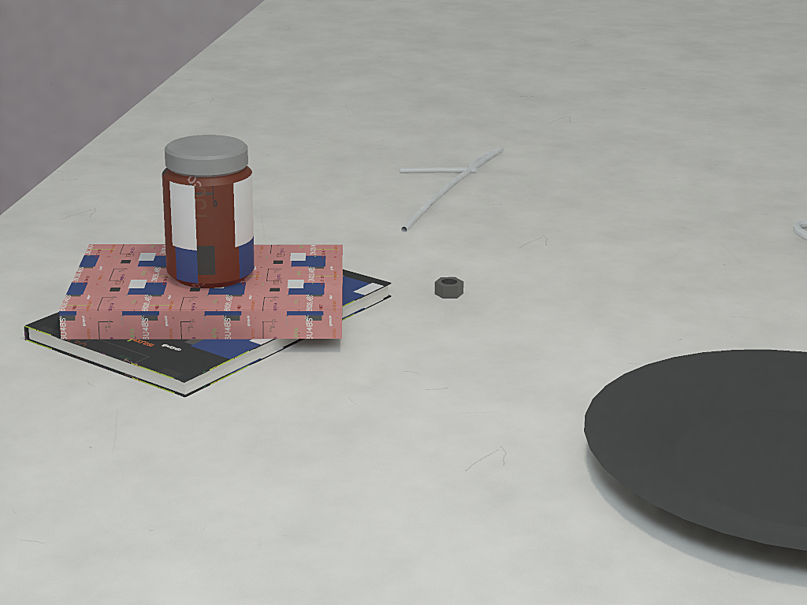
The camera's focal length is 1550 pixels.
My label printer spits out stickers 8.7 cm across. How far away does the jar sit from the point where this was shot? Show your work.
True size: about 6.1 cm
Edges: (164, 212), (252, 210)
Size in the image = sqrt((252 - 164)^2 + (212 - 210)^2) = 88 px
Depth = focal length * true size / size in the image = 1550 * 6.1 / 88 = 107.4 cm
